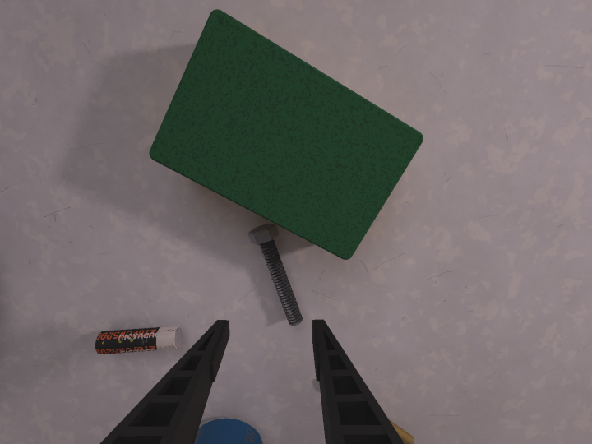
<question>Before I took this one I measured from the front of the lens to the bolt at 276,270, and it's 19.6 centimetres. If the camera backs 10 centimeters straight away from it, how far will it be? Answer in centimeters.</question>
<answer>29.6 centimeters</answer>
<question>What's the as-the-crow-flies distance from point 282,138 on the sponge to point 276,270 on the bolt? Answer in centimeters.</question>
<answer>8.2 centimeters</answer>
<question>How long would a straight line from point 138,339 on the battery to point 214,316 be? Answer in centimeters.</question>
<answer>4.8 centimeters</answer>
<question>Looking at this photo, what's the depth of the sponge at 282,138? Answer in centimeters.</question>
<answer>15.1 centimeters</answer>
